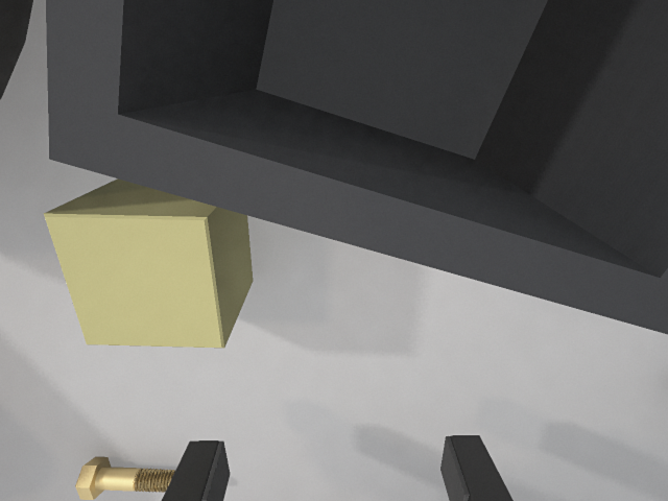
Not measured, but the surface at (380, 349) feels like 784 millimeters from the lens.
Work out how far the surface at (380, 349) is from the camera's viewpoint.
125 millimeters
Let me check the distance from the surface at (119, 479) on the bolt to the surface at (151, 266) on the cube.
116 millimeters
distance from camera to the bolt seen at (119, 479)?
143 millimeters
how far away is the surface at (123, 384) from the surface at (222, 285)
81 millimeters
